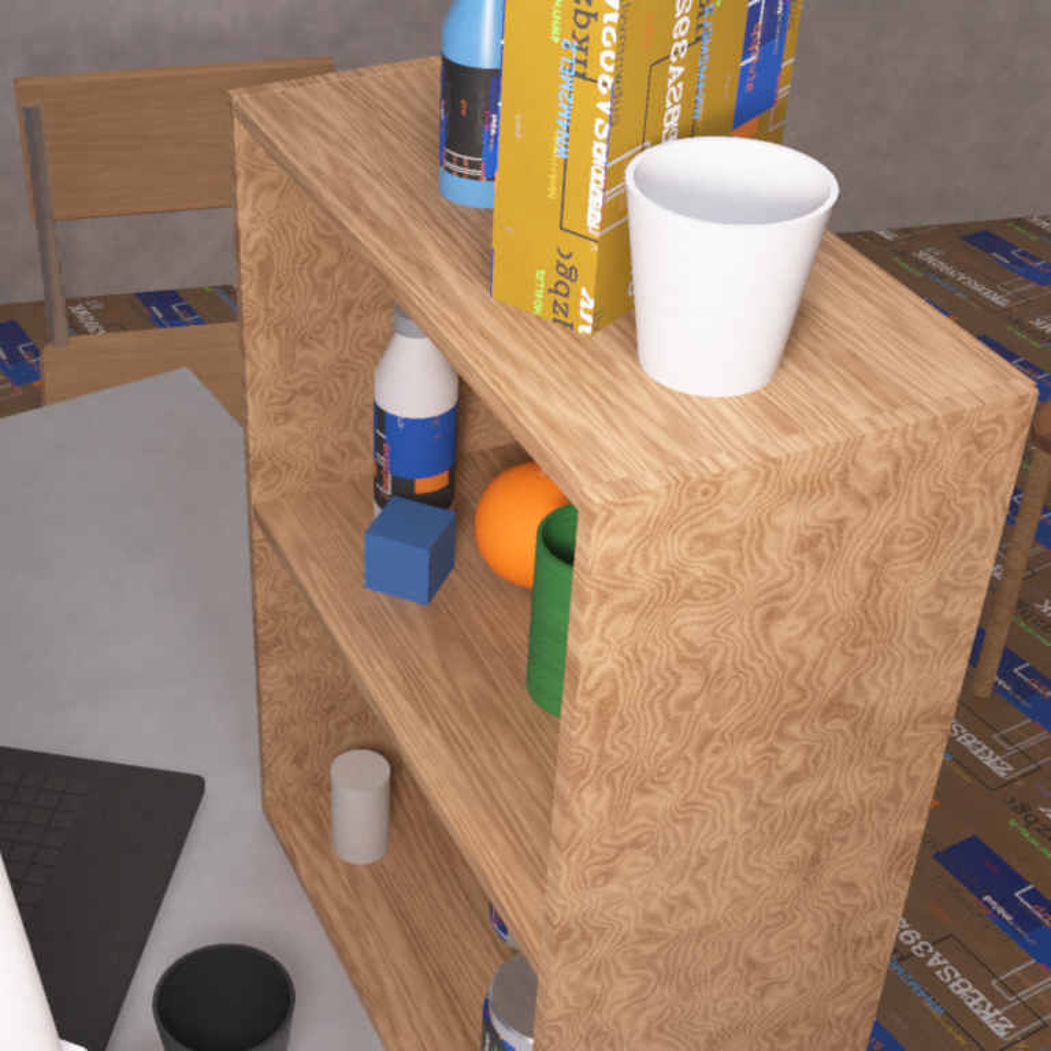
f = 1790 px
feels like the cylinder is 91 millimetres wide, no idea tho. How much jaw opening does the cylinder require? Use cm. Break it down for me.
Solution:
Depth: about 131.1 cm
Edge pixels: (331, 807), (389, 807)
Span in the image = 389 - 331 = 58 px
Physical span = depth * span in the image / focal length = 131.1 * 58 / 1790 = 4.2 cm
